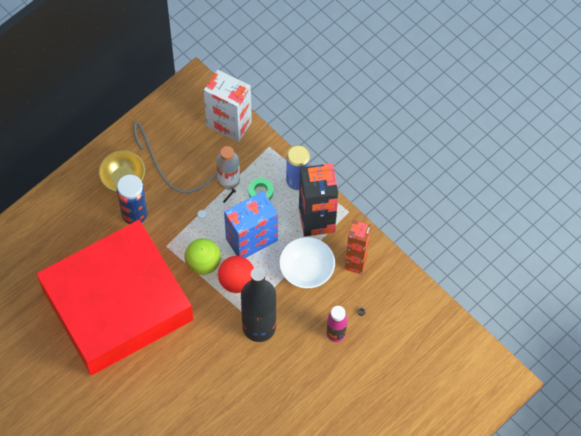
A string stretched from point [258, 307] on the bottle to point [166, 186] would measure 48 cm.
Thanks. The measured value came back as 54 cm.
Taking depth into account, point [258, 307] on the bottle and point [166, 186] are 54 cm apart.
